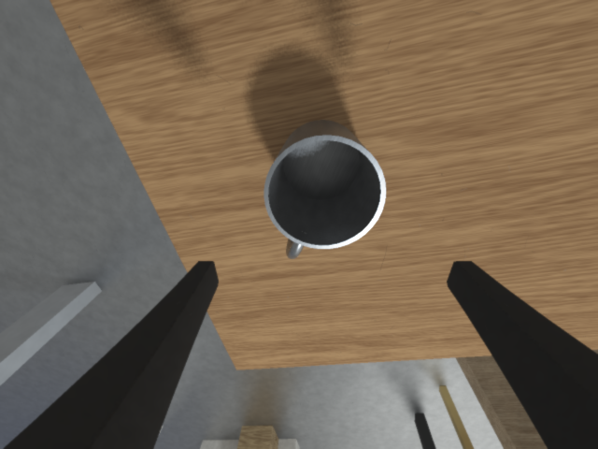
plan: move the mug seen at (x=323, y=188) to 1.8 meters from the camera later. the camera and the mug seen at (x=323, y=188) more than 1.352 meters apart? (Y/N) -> N
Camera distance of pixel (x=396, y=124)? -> 0.223 meters
